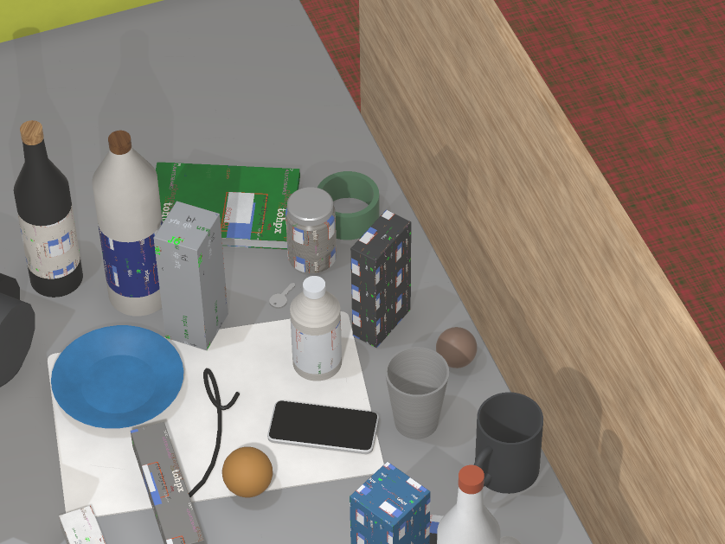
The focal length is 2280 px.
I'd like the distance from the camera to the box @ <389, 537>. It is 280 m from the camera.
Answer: It looks closer to 275 cm, so I'd double-check that 280 m.
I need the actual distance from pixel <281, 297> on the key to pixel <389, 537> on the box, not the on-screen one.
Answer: 57 cm.
